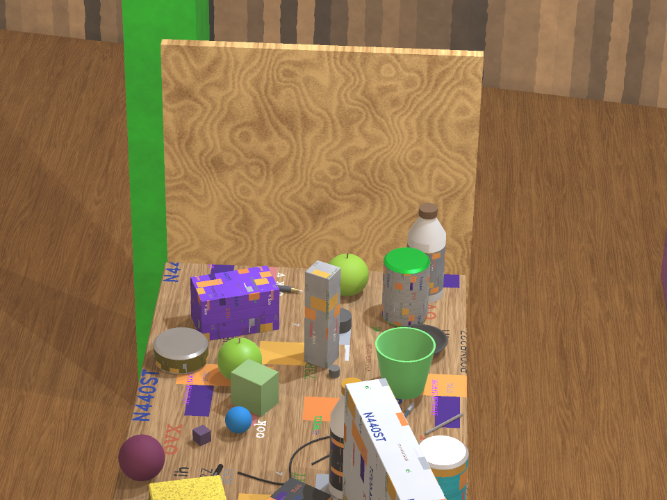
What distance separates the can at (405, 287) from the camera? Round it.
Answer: 3.2 m
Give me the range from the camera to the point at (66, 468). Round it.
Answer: 4.3 m
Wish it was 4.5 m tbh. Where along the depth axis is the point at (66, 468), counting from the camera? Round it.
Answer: 4.3 m
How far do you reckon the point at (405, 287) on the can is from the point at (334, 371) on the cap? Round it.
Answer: 0.2 m
